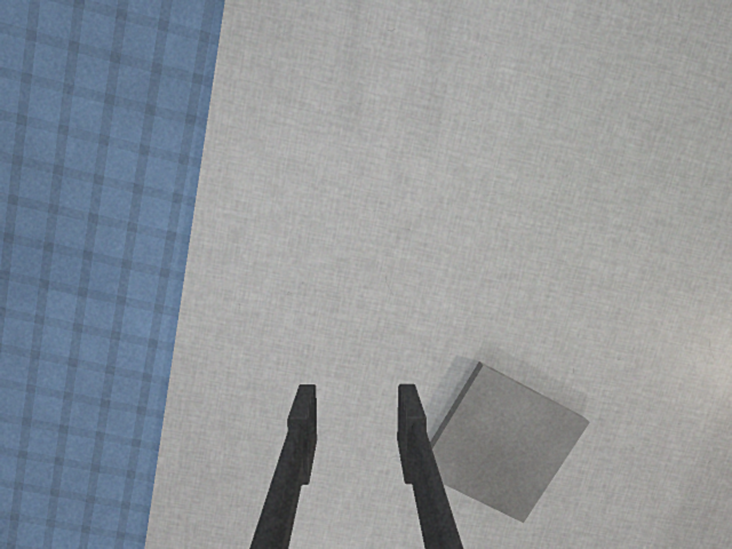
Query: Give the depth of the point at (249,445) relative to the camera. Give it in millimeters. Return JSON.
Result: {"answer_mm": 200}
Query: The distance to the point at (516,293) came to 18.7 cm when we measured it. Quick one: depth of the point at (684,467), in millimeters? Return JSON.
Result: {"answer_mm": 205}
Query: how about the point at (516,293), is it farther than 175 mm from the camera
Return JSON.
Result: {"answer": true}
